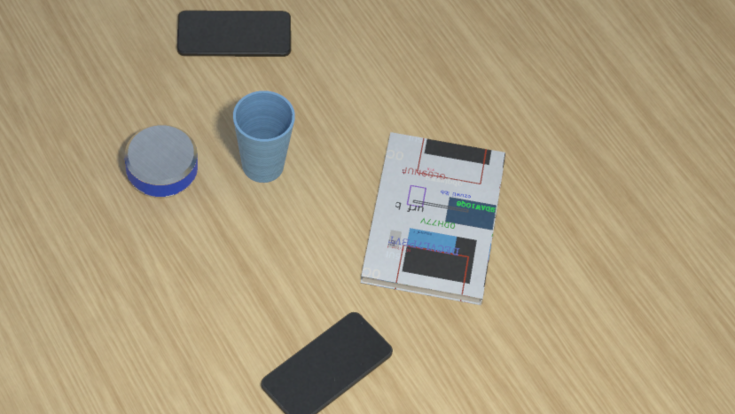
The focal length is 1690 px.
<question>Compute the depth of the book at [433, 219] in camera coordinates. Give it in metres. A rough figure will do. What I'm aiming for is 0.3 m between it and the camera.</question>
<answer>2</answer>
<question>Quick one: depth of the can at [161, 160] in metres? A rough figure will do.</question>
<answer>2</answer>
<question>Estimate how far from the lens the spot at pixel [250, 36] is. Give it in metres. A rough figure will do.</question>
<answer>2.1</answer>
